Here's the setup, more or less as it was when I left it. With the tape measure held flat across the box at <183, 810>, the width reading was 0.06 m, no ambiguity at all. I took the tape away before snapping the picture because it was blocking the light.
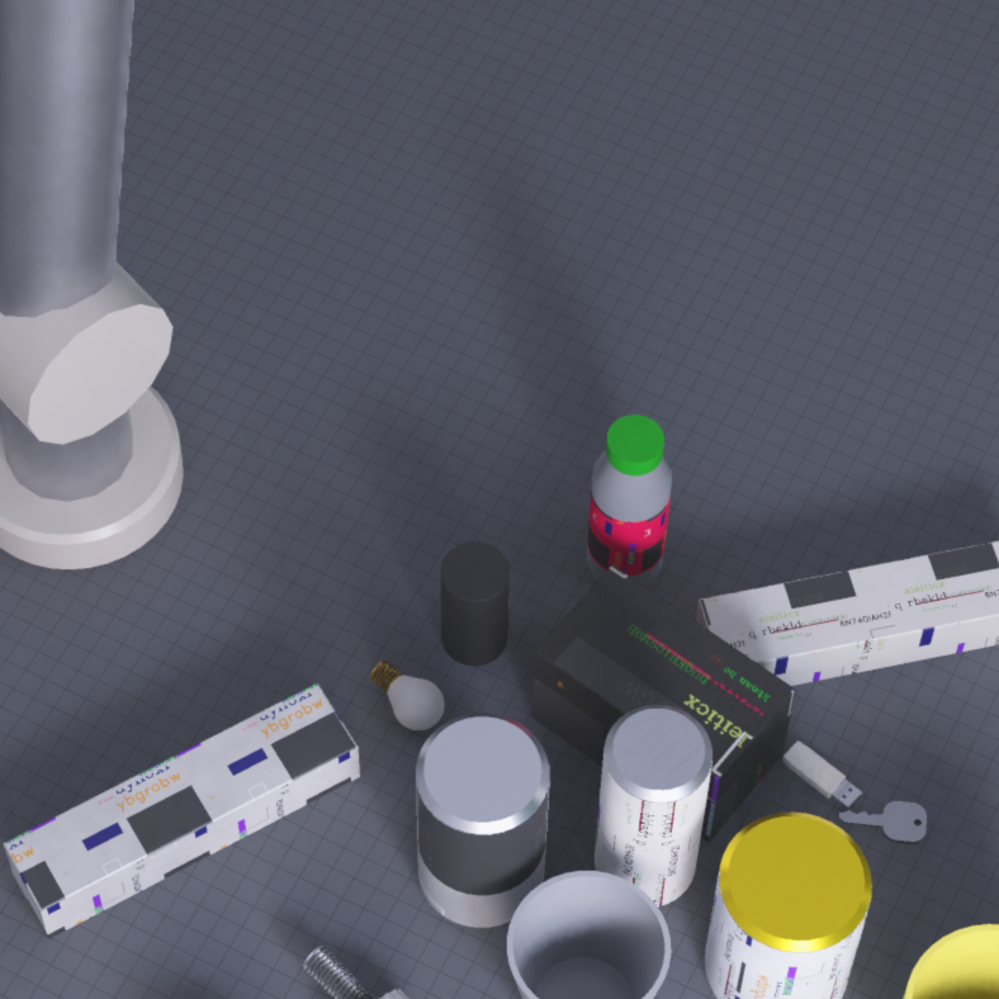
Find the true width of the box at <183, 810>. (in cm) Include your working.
True size = 6.0 cm (from the question)
No estimate is needed, so the answer is 6.0 cm.
